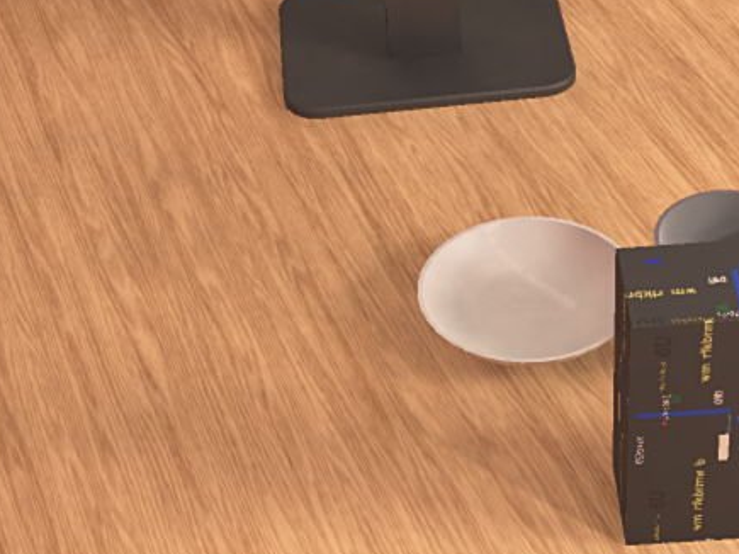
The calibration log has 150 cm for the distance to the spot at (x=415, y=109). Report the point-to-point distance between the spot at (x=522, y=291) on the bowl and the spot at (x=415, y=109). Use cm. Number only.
23.6
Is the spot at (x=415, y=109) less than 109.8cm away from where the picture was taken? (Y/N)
N.
